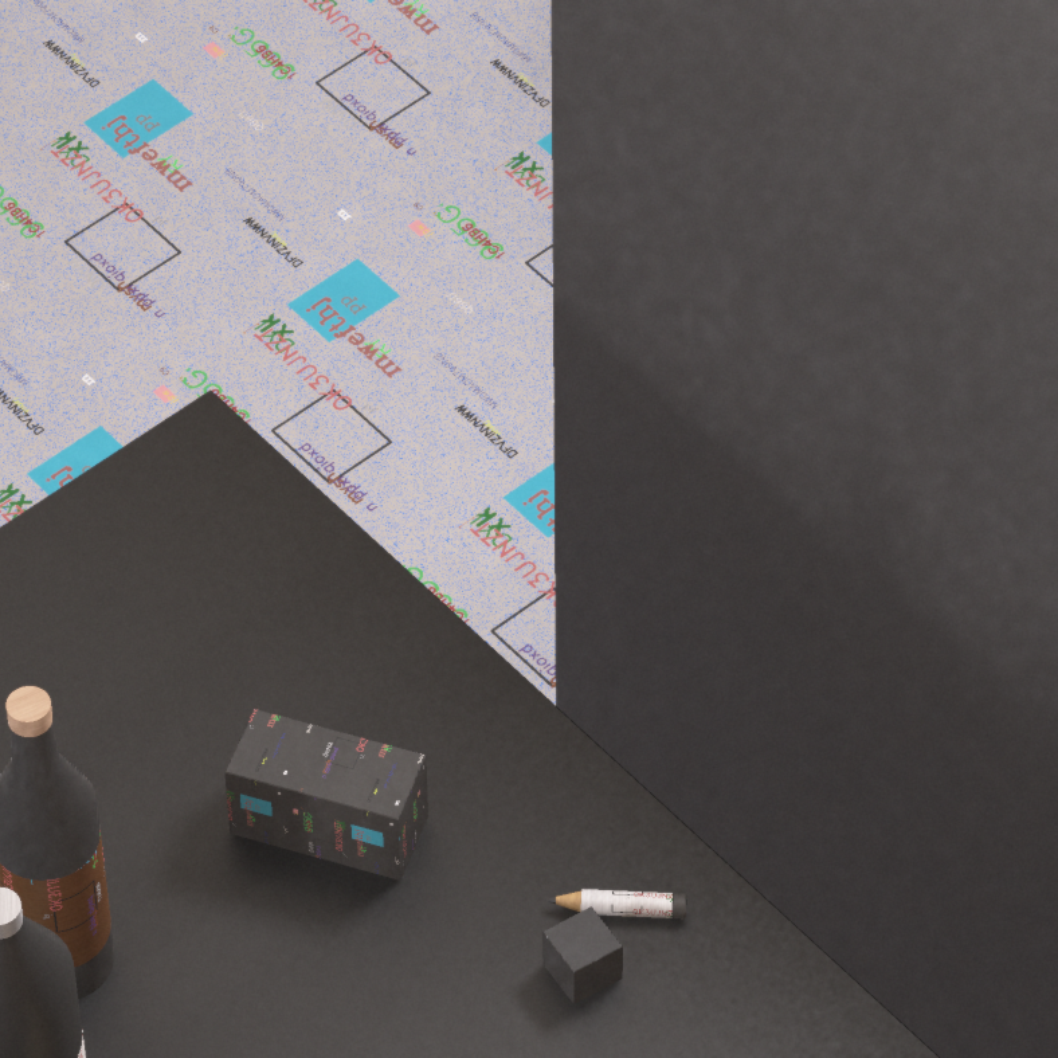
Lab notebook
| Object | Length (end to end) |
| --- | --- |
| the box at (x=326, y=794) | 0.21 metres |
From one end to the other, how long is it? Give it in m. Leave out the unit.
0.21

